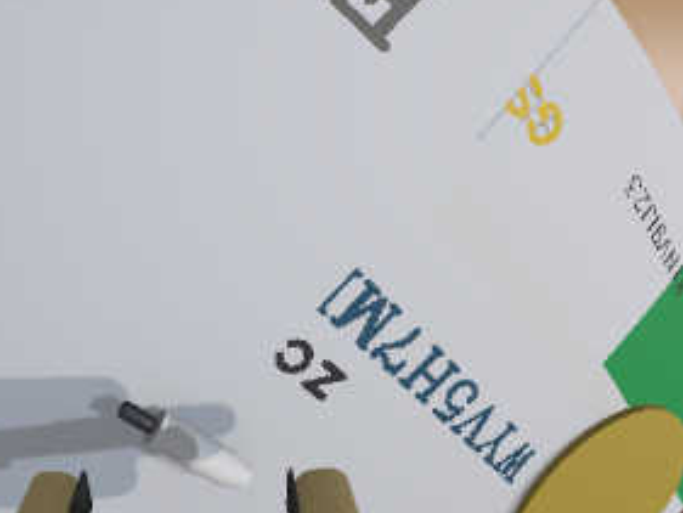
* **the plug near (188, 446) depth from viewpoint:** 0.14 m
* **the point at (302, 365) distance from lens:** 0.15 m
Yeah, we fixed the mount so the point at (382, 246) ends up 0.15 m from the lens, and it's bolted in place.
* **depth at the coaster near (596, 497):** 0.2 m
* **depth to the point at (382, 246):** 0.15 m
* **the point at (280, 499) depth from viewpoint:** 0.17 m
